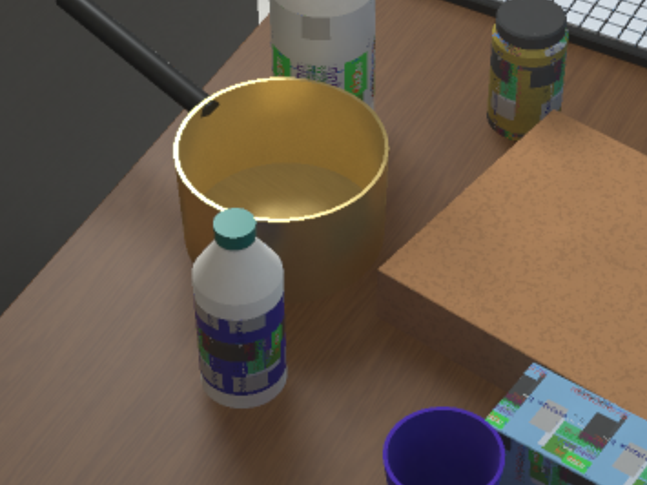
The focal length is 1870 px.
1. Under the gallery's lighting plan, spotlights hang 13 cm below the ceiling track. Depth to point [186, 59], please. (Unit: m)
2.07 m.
